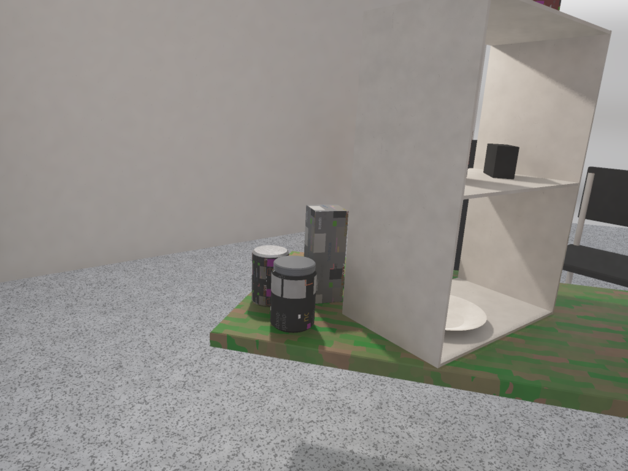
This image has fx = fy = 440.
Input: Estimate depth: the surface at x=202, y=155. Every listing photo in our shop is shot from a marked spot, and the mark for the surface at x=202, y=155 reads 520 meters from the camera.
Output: That 520 meters doesn't fit this picture. I'd estimate 3.207 meters.
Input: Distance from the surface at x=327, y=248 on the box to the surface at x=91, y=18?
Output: 2.478 meters.
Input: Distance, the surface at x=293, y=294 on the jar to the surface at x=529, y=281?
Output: 0.535 meters.
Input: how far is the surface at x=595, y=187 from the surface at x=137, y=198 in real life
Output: 2.673 meters.
